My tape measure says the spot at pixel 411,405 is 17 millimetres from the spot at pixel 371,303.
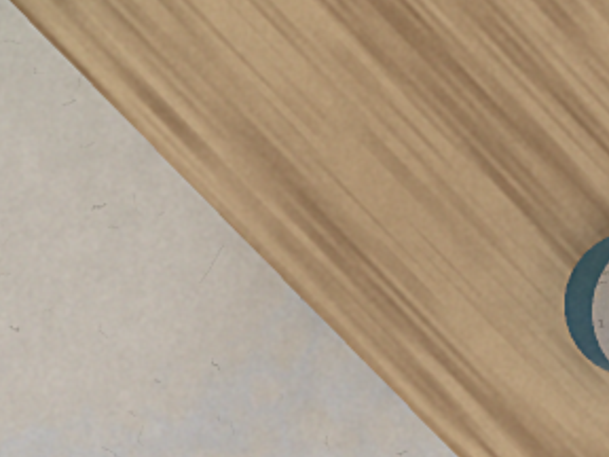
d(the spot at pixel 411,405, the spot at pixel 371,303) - 17 millimetres
